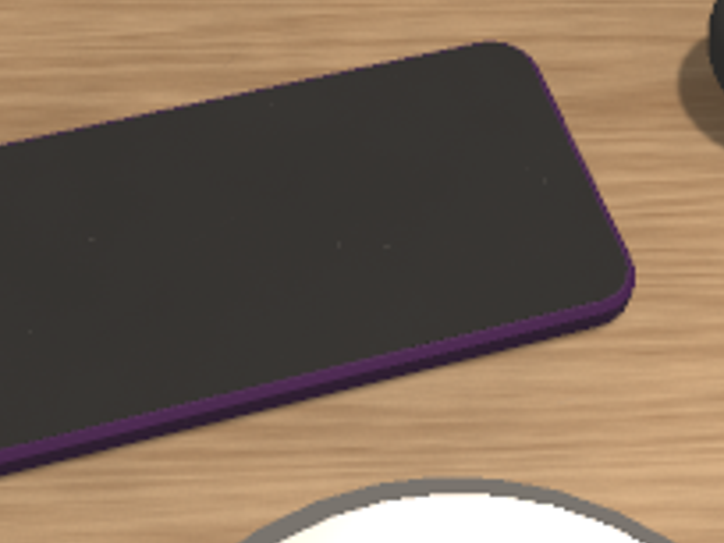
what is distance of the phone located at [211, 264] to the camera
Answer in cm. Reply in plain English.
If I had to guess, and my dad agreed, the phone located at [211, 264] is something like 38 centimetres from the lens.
Estimated at 28.1 cm.
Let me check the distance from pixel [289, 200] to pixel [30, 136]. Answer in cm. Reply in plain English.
My estimate is 6.2 cm.
